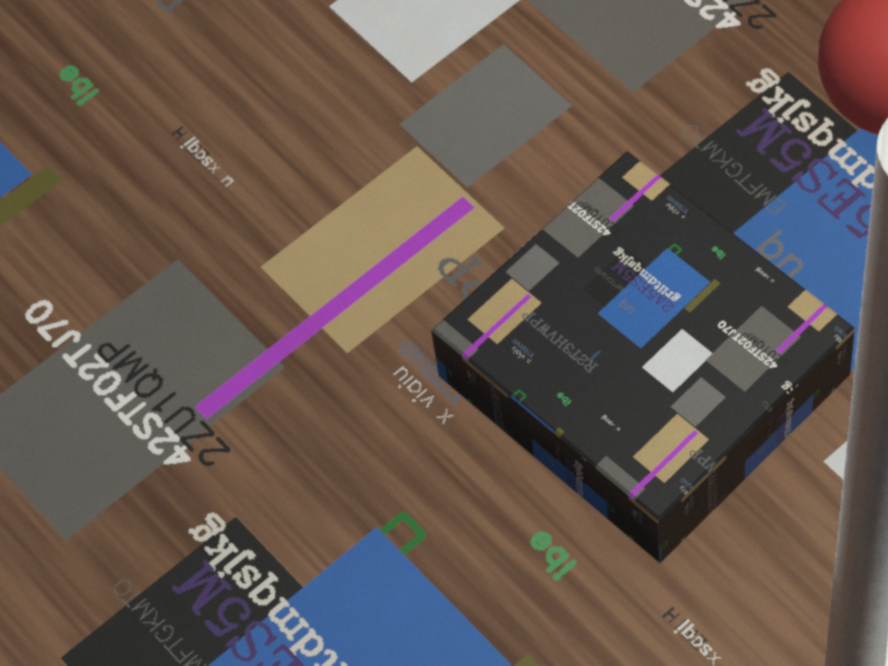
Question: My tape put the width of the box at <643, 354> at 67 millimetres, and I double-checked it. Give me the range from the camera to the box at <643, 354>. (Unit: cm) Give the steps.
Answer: Real size ≈ 6.7 cm (given)
Opposite edges: (523, 247), (768, 454)
Size in the image = √((768 - 523)² + (454 - 247)²) = 321 px
Focal length ≈ 2850 px
Depth = focal length × real size / size in the image = 2850 × 6.7 / 321 = 59.5 cm
